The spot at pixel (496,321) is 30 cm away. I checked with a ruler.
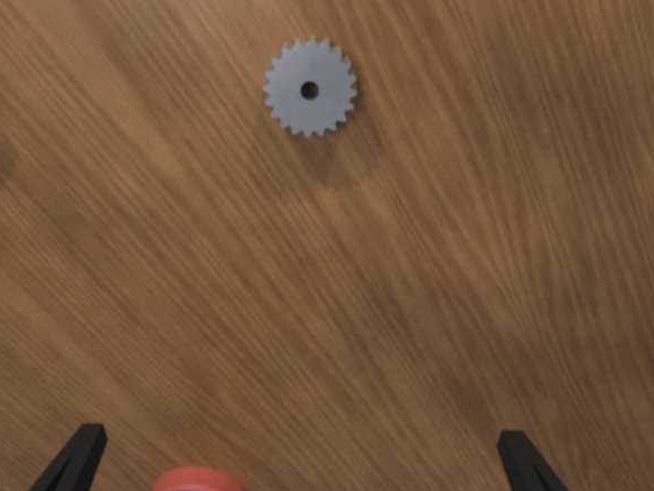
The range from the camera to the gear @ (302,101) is 21.9 cm.
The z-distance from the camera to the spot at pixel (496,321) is 30 cm.
